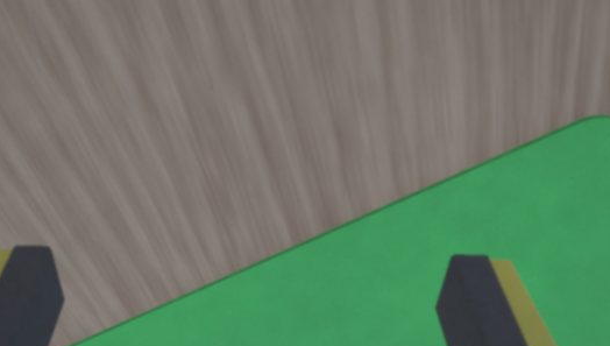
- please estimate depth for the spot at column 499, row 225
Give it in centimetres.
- Around 18.1cm.
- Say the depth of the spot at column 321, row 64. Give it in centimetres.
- 14.4cm from the camera.
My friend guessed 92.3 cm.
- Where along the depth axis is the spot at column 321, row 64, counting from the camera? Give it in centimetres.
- It's roughly 14.4cm from the lens.
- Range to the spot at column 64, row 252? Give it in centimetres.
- 17.7cm, roughly.
